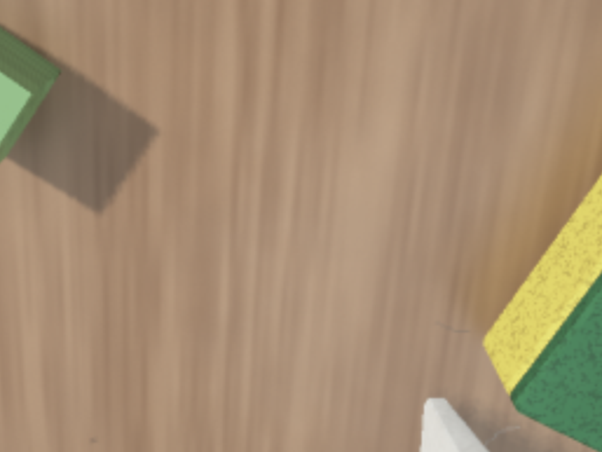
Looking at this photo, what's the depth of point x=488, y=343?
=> 21.9 cm.
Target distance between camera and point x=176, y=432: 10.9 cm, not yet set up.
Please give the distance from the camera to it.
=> 23.3 cm.
